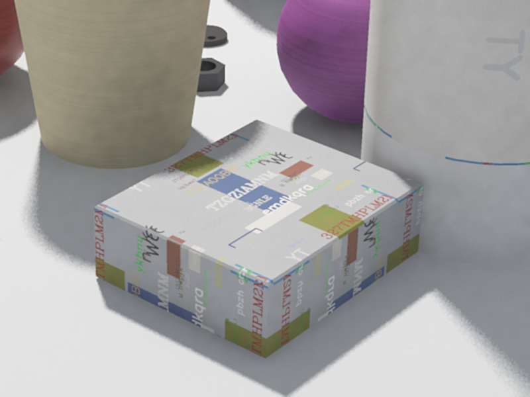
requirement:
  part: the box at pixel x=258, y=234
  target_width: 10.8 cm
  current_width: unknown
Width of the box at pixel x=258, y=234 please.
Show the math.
Distance: about 56.9 cm
Opposite edges: (129, 188), (373, 282)
Apparent span = sqrt((373 - 129)^2 + (282 - 188)^2) = 261 px
Focal length: about 1650 px
Physical span = distance * apparent span / focal length = 56.9 * 261 / 1650 = 9.0 cm
